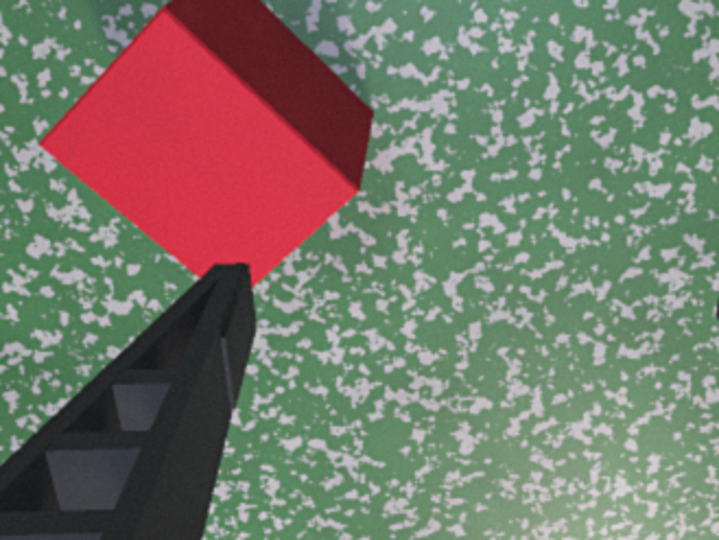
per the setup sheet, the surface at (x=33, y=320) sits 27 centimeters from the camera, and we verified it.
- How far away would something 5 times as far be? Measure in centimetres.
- That comes to 135 cm.
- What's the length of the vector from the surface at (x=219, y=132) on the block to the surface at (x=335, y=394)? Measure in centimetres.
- Straight line: 12 cm.
